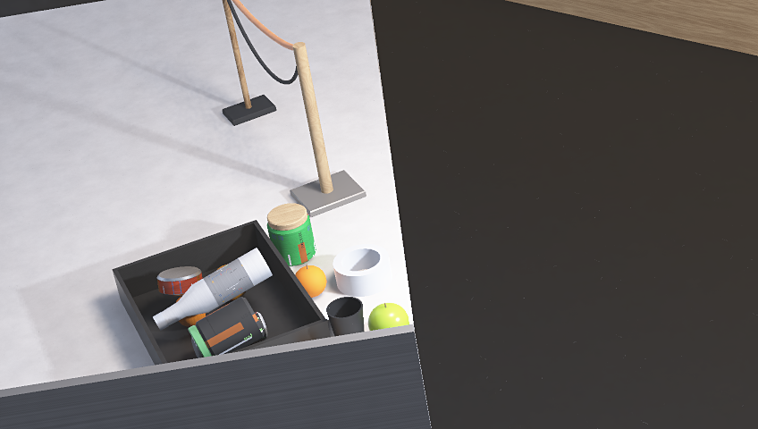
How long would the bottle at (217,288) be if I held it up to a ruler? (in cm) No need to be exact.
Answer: Roughly 23 centimetres.
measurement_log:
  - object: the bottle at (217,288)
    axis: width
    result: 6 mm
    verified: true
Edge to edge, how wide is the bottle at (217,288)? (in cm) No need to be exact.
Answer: It looks closer to 6 centimetres, so I'd double-check that 6 mm.
